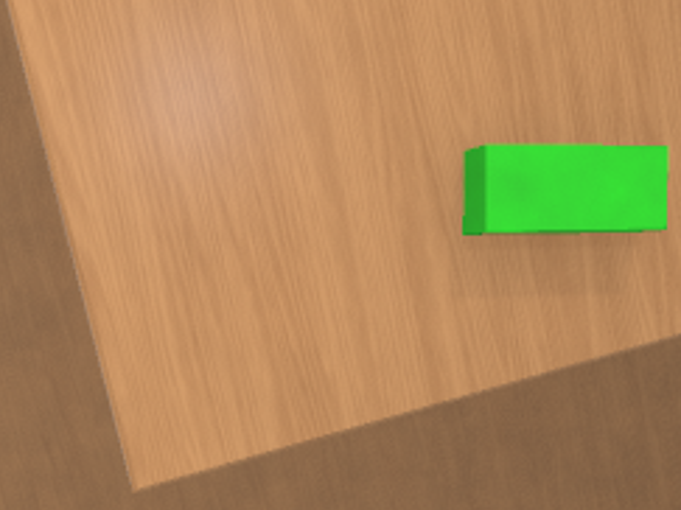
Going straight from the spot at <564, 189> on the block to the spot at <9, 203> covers 75.9 cm.
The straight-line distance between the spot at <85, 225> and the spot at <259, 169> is 7.3 cm.
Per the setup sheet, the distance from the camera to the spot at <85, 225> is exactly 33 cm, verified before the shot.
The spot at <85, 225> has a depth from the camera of 33 cm.
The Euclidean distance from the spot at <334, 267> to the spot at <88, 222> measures 11.1 cm.
